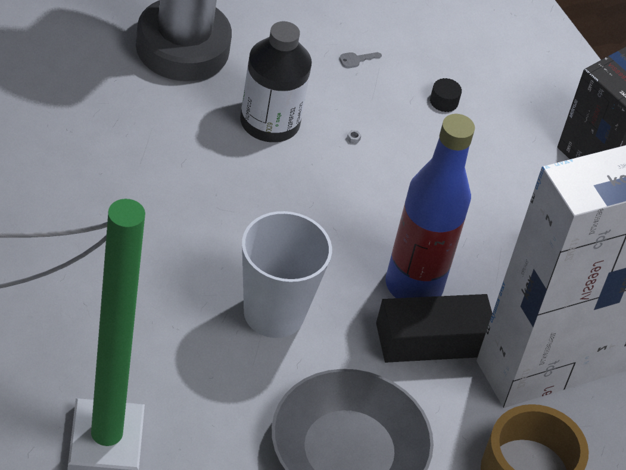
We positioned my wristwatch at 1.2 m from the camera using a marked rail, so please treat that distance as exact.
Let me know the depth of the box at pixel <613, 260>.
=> About 1.69 m from the camera.
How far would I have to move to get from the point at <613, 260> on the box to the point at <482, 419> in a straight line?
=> About 0.22 m, straight-line.
